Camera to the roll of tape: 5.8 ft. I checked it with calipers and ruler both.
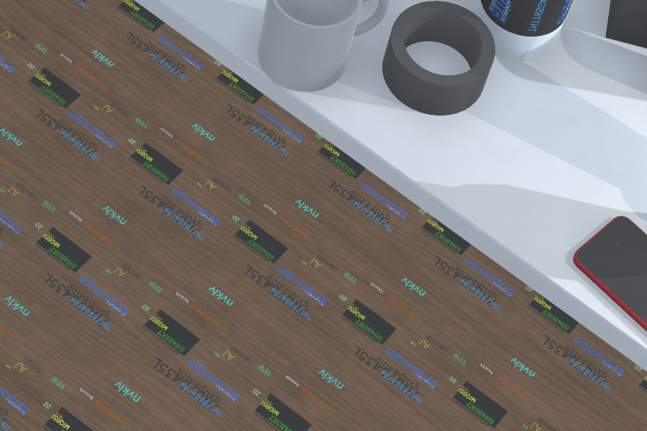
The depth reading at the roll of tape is 5.8 ft.
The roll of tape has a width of 0.3 ft.
